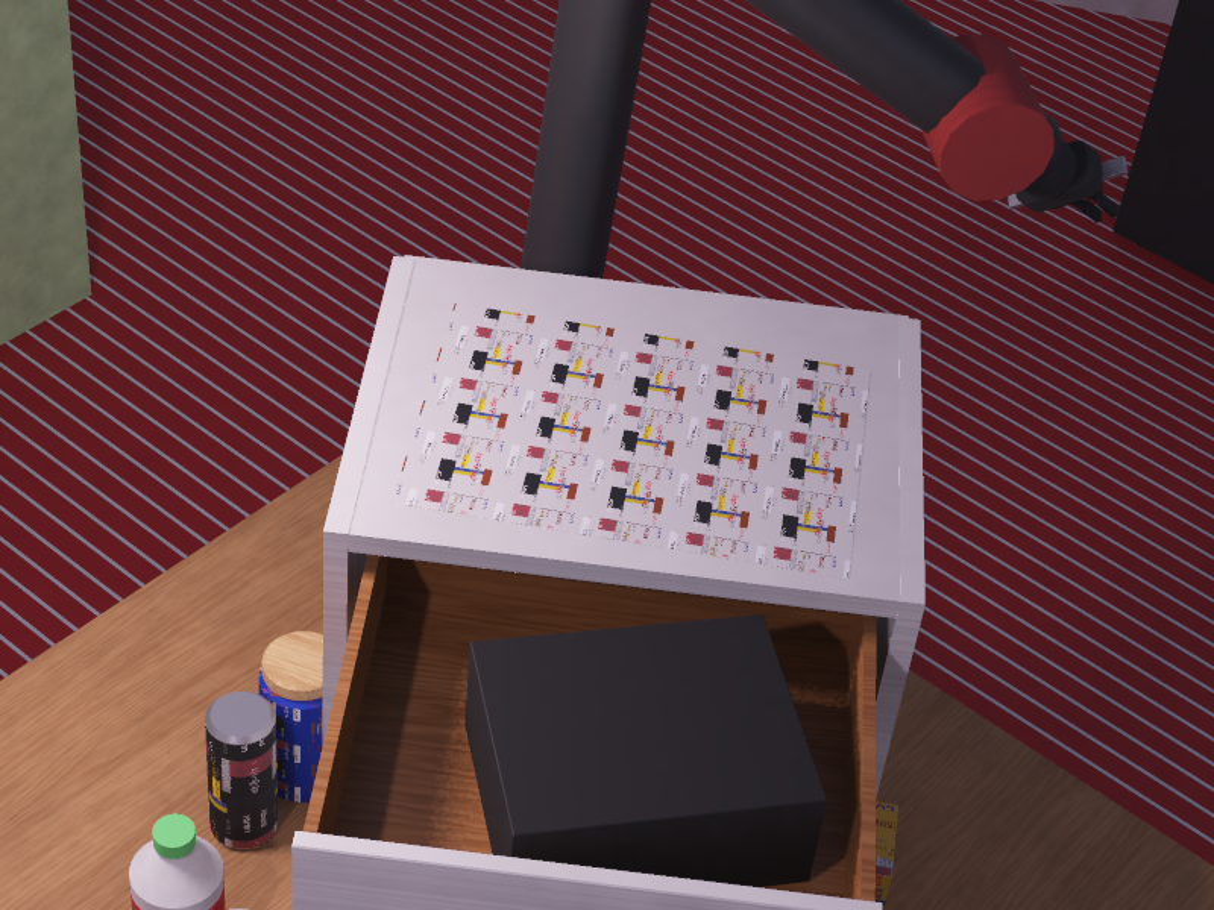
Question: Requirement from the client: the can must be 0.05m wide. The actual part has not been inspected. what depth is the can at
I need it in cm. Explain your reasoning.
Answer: Real size: about 5.1 cm
Endpoints: (208, 771), (276, 769)
Size in pixels = sqrt((276 - 208)^2 + (771 - 769)^2) = 68 px
Focal length: about 2350 px
Depth = focal length * real size / size in pixels = 2350 * 5.1 / 68 = 176.2 cm
